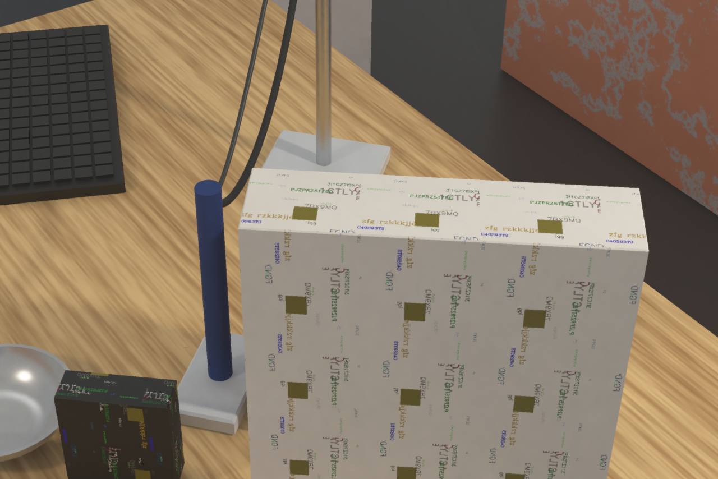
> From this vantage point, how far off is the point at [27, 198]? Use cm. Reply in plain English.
The range from the camera to the point at [27, 198] is 124.7 cm.
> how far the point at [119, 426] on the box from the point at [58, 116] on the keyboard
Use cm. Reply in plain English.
The Euclidean distance from the point at [119, 426] on the box to the point at [58, 116] on the keyboard measures 48.3 cm.
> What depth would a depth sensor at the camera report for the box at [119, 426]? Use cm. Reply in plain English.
Seen from the camera, the box at [119, 426] lies at a depth of 94.4 cm.
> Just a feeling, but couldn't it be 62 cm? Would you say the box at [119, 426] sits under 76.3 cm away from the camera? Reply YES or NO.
NO
